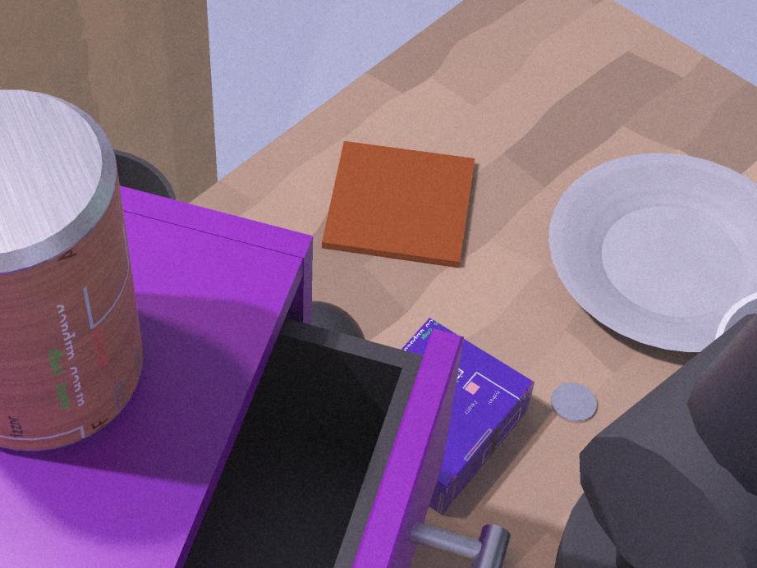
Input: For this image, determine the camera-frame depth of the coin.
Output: 30.9 in
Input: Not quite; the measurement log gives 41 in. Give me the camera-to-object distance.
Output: 41 in
